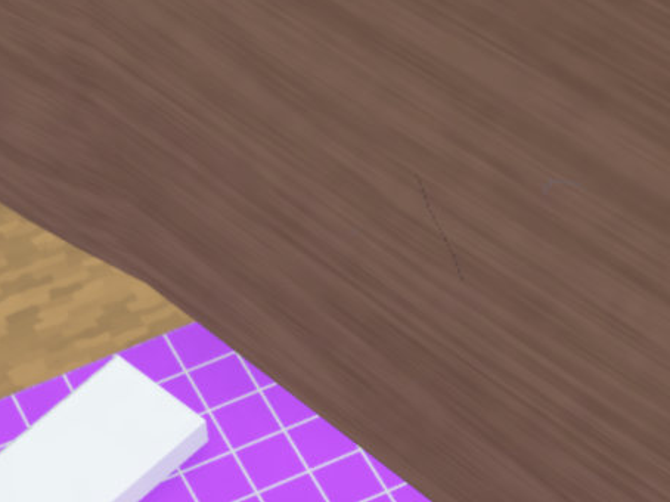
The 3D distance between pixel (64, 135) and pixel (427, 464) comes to 57 mm.
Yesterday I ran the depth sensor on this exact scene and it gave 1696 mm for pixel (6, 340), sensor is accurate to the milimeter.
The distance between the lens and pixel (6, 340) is 1696 mm.
